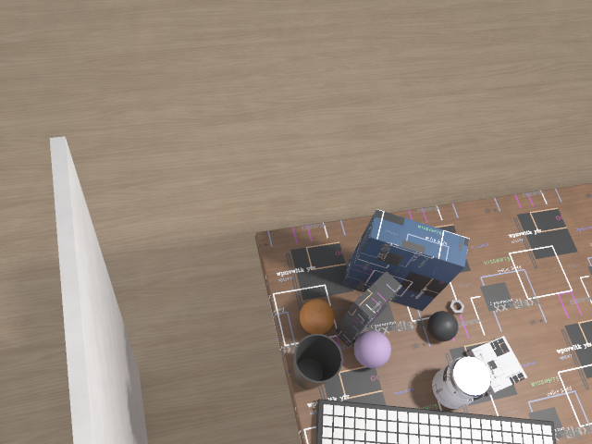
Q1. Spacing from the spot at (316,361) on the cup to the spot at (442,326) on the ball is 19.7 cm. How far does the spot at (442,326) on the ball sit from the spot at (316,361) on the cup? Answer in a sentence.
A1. I get 19.7 cm.

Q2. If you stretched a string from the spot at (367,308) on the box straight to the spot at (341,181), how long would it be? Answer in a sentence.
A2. It comes to 119.7 cm.

